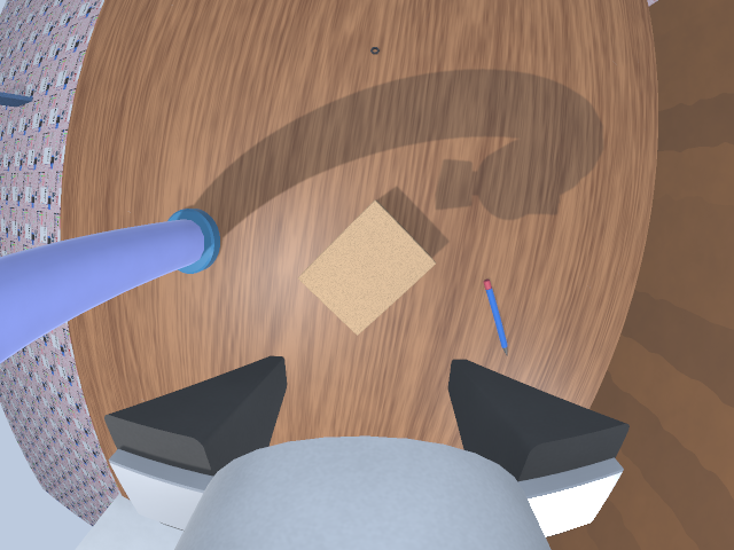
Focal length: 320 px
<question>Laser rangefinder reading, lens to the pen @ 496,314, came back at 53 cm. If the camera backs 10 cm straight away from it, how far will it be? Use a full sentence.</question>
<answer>That comes to 63 cm.</answer>
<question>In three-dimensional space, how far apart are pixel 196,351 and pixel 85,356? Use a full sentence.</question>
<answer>Taking depth into account, pixel 196,351 and pixel 85,356 are 42.5 cm apart.</answer>
